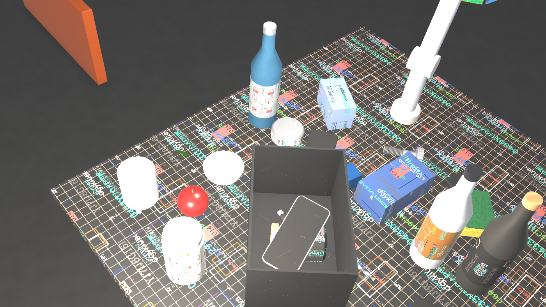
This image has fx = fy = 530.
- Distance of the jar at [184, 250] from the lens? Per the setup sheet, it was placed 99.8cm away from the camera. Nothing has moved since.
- 99.8cm
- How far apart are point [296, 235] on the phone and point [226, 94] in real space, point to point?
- ~139cm
